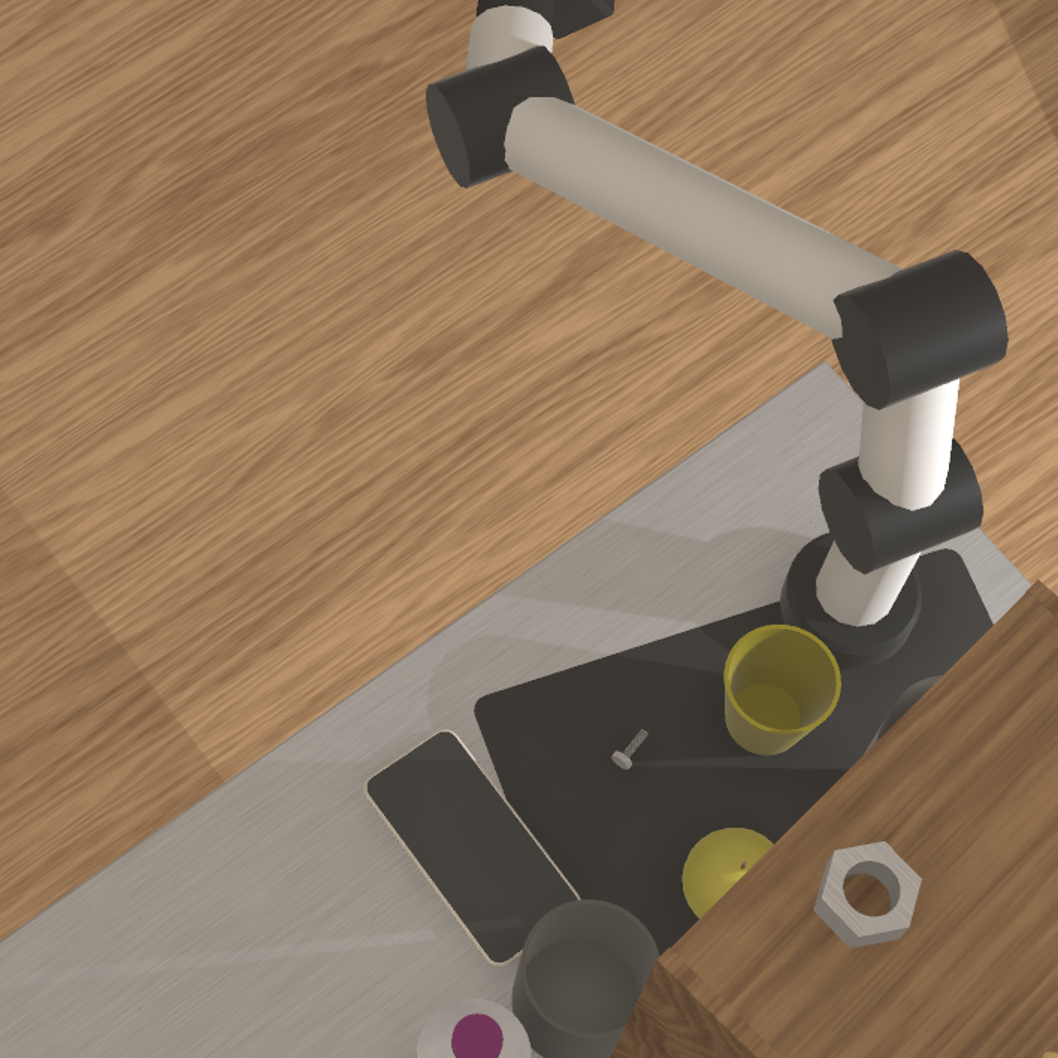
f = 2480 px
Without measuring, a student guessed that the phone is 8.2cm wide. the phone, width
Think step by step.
Distance from the camera: about 164.7 cm
Edges: (427, 880), (516, 813)
Apparent span = sqrt((516 - 427)^2 + (880 - 813)^2) = 111 px
True span = distance from the camera * apparent span / focal length = 164.7 * 111 / 2480 = 7.4 cm
